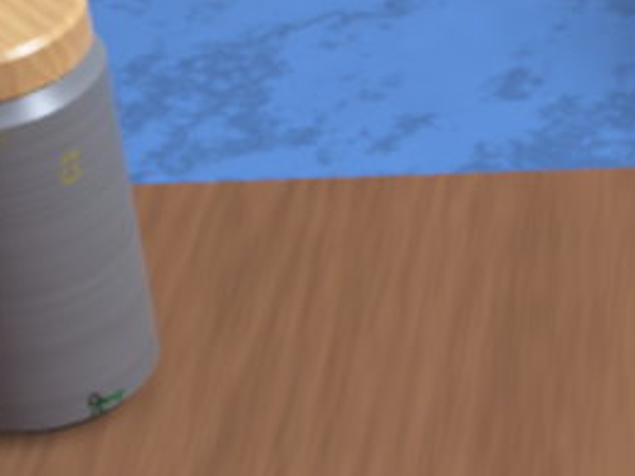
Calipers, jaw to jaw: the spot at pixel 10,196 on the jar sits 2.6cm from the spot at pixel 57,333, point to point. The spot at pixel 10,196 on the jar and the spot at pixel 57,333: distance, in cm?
2.6
